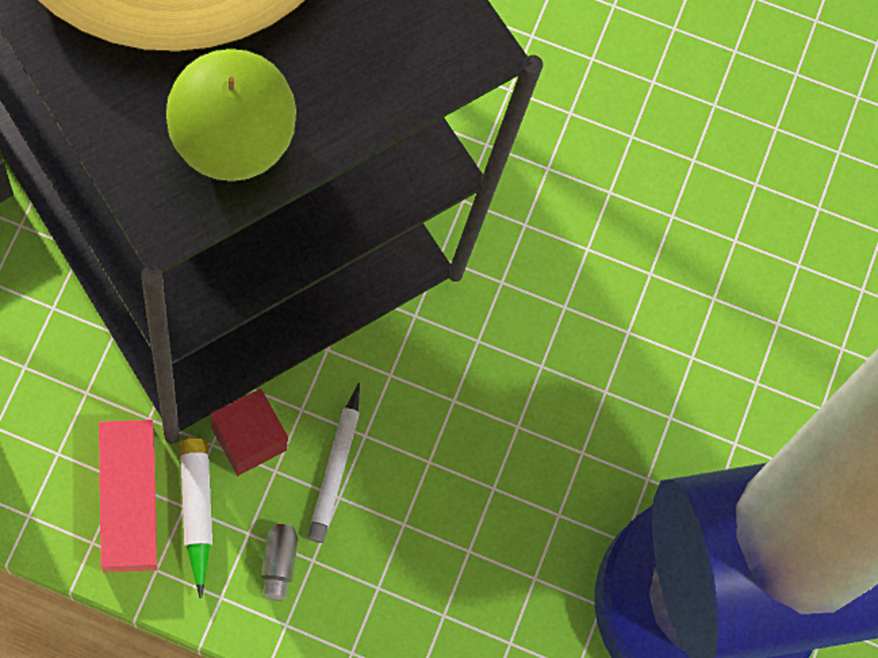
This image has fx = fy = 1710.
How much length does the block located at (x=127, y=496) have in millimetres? Roughly 100mm
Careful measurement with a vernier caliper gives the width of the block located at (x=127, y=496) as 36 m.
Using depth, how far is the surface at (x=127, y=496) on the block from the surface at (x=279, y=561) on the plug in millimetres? Roughly 108mm
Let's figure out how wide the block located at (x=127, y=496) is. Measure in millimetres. It looks closer to 36mm, so I'd double-check that 36 m.
